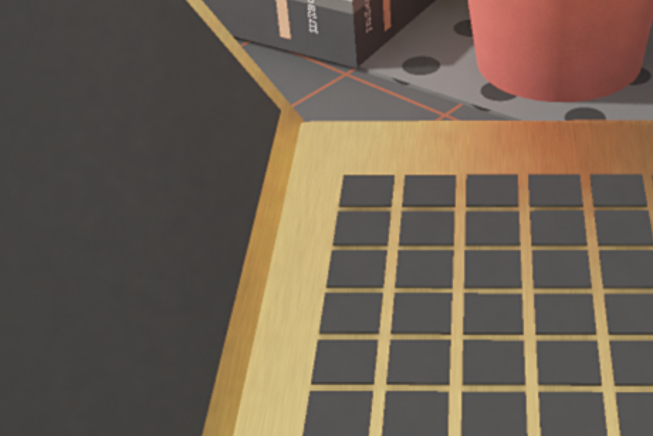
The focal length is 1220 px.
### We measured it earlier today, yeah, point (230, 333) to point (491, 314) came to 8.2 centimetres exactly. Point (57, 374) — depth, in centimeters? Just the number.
30.2

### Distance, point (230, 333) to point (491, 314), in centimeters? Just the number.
8.2

